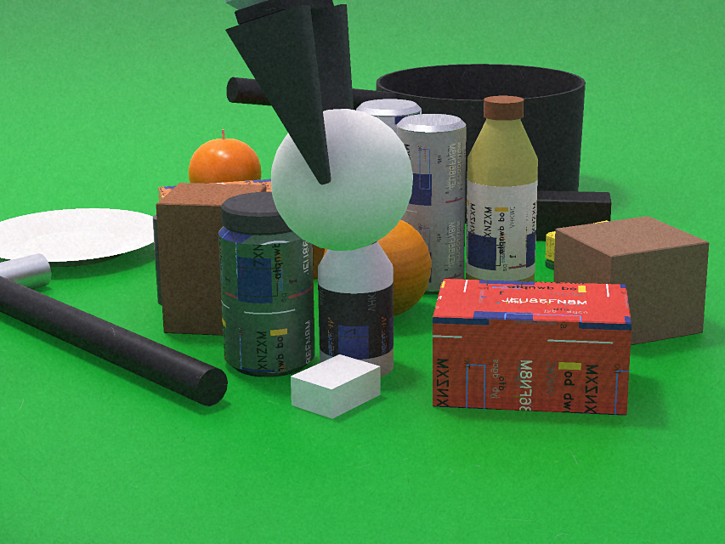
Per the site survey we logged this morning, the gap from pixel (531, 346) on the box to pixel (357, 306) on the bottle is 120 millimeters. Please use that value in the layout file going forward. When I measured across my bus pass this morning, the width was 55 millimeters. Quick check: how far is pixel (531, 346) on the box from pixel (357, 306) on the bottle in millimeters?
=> 120 millimeters
